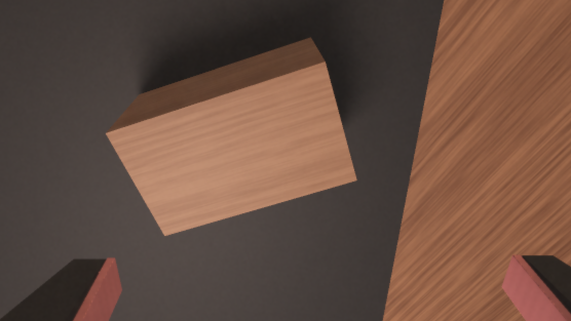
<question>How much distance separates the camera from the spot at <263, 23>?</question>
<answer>The spot at <263, 23> sits about 19 centimeters away.</answer>
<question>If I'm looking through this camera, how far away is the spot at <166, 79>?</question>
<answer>About 20 centimeters.</answer>
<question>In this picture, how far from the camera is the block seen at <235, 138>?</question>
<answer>I'd estimate 16 centimeters.</answer>
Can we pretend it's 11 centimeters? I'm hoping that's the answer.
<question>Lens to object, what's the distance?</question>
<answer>Estimated at 16 centimeters.</answer>
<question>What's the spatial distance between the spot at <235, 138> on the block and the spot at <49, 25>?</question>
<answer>I get 11 centimeters.</answer>
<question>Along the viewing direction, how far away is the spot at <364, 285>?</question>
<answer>Its depth is about 27 centimeters.</answer>
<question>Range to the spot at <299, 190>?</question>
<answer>Roughly 18 centimeters from the viewpoint.</answer>
